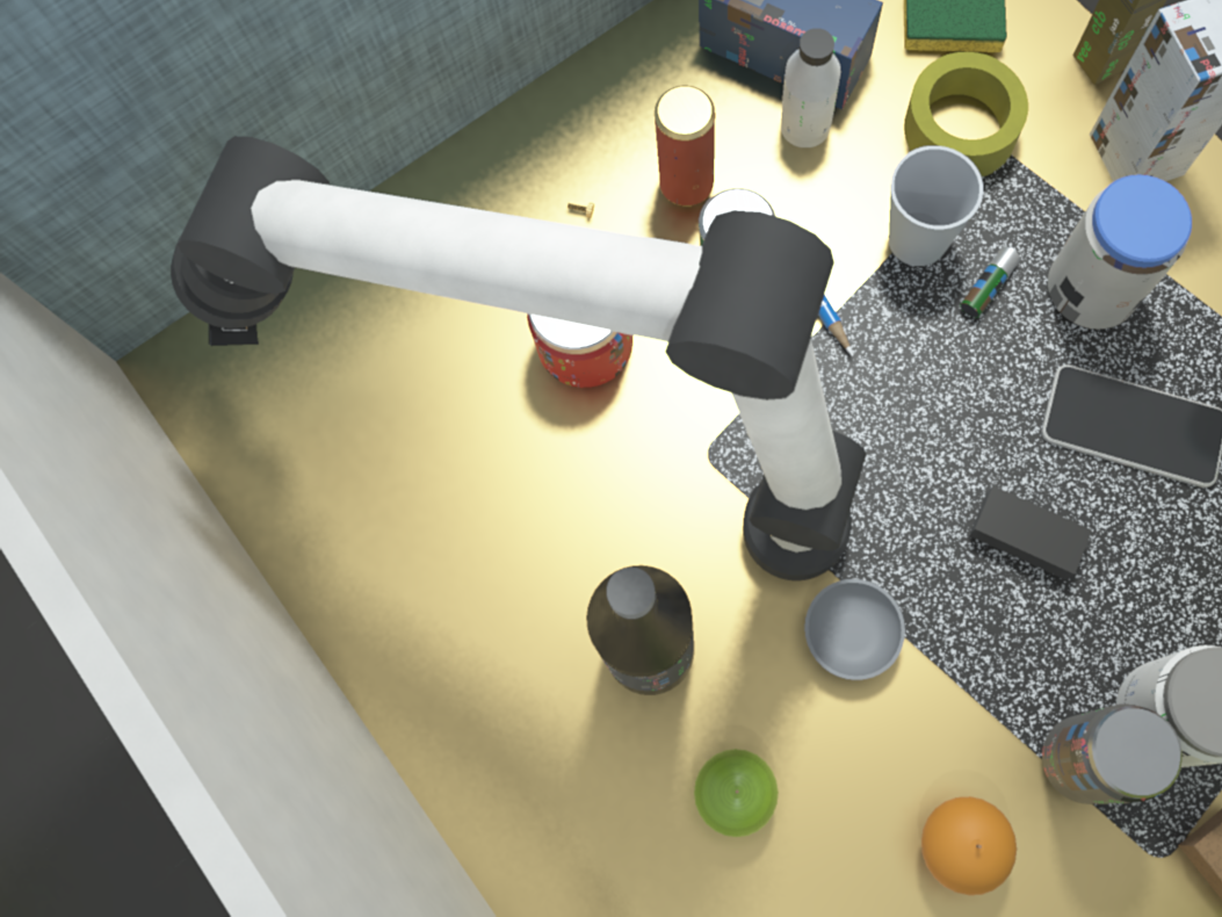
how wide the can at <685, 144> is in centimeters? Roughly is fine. 5 centimetres
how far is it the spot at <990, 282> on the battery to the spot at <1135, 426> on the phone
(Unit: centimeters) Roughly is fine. 18 centimetres
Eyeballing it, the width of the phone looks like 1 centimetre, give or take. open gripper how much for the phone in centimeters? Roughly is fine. 7 centimetres
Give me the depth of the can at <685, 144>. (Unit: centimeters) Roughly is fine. 111 centimetres
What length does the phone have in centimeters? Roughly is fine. 15 centimetres
